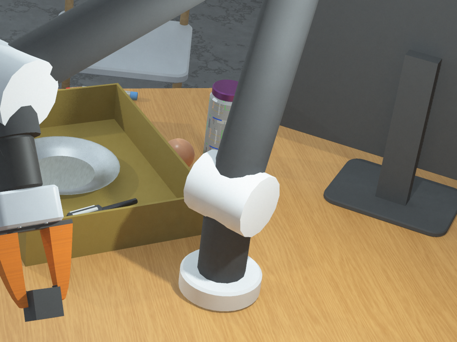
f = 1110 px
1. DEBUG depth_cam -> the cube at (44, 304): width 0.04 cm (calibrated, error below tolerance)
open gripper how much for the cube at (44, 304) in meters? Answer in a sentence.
I think there's been a mix-up: it looks like 0.04 metres, not 0.04 cm.
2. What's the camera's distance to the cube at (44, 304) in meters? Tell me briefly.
1.29 metres, roughly.
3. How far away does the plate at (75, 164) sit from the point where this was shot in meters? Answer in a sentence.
It's 1.91 metres away.
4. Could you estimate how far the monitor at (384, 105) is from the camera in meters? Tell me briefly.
Depth: 1.87 metres.
